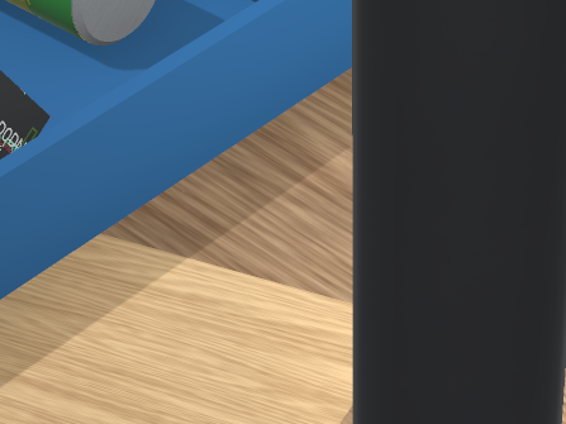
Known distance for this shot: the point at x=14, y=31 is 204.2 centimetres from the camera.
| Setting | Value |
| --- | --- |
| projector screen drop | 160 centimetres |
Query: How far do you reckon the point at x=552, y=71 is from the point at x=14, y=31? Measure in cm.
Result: 114.7 centimetres
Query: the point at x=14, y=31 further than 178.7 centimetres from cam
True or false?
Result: true
